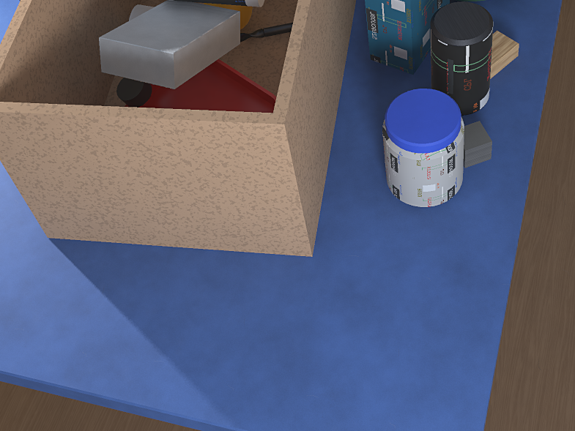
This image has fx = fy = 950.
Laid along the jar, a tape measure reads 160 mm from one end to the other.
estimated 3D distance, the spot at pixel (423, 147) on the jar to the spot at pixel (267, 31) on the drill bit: 427 mm
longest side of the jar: 160 mm
